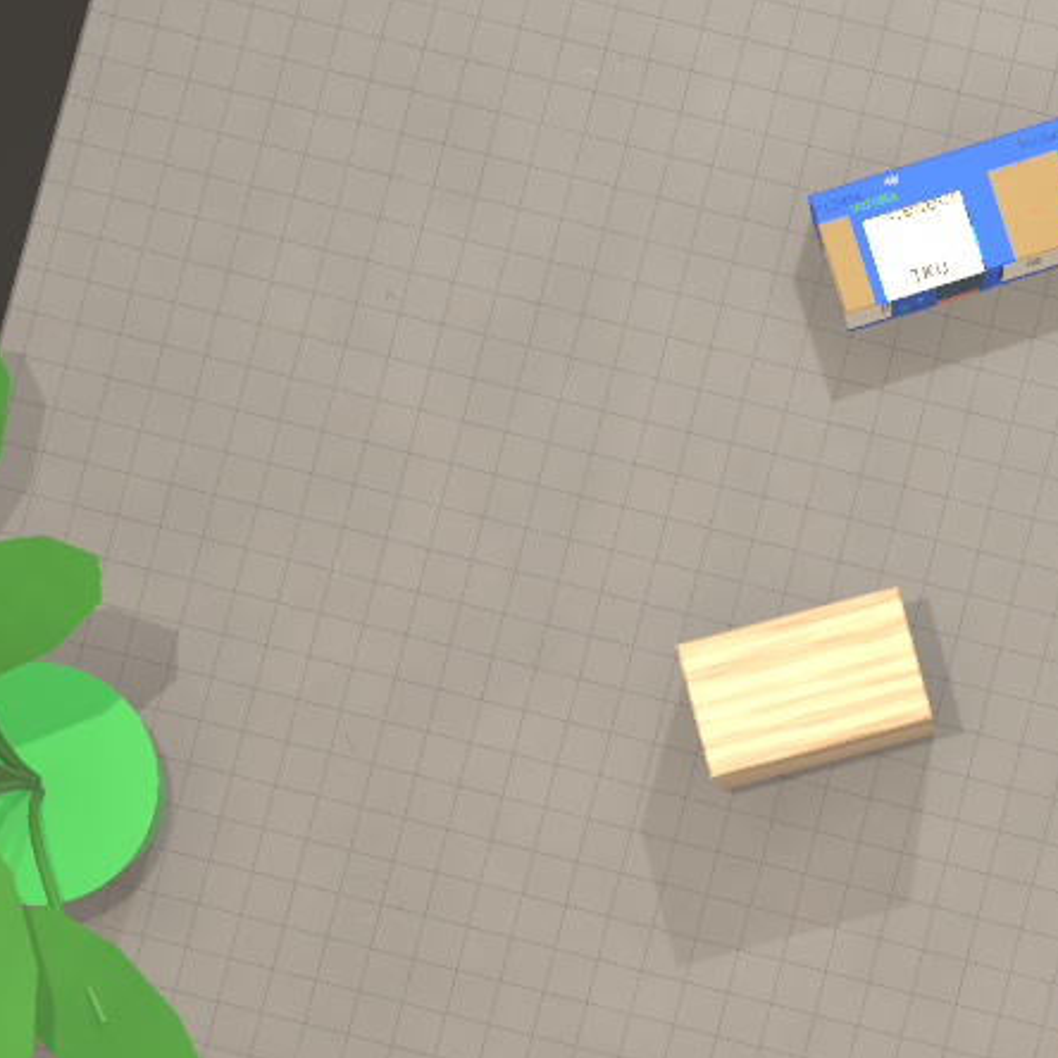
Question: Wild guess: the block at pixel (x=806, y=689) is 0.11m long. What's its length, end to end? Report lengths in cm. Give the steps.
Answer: Distance ~ 146.7 cm
Edges: (697, 717), (915, 659)
Size in pixels = sqrt((915 - 697)**2 + (717 - 659)**2) = 226 px
Focal length ~ 3940 px
Real size = distance * size in pixels / focal length = 146.7 * 226 / 3940 = 8.4 cm
